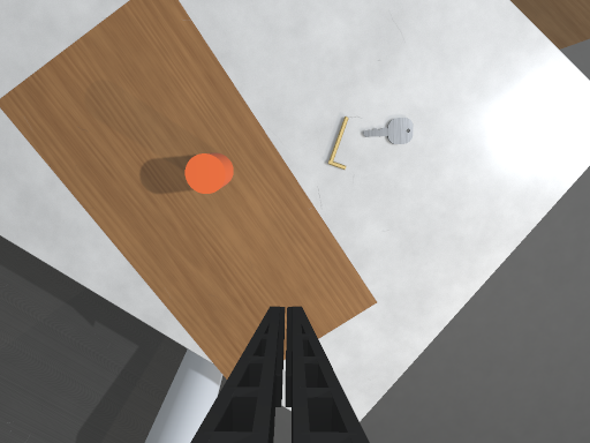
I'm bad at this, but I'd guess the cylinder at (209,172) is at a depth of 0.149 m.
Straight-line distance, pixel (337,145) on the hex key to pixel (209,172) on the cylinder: 0.138 m.
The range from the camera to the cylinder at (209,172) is 0.301 m.
